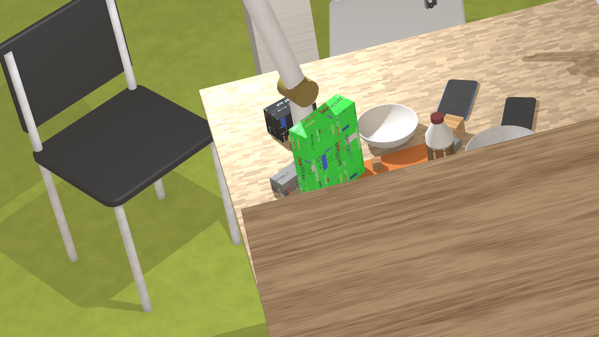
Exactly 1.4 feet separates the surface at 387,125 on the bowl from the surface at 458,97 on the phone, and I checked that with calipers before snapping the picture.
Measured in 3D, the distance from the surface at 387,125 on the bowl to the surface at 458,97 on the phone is 1.4 feet.
